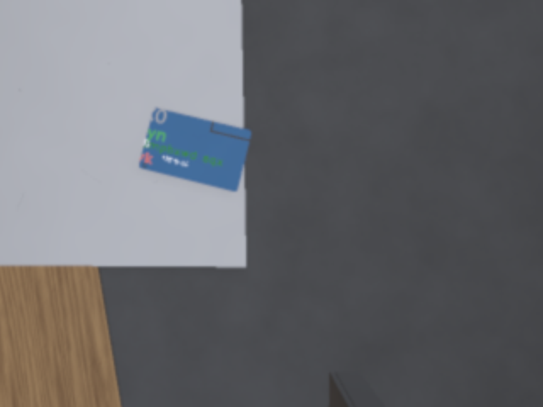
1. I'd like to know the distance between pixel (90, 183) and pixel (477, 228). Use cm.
31.8 cm
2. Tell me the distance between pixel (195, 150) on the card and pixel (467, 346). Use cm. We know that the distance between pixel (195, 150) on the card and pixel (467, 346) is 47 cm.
47 cm
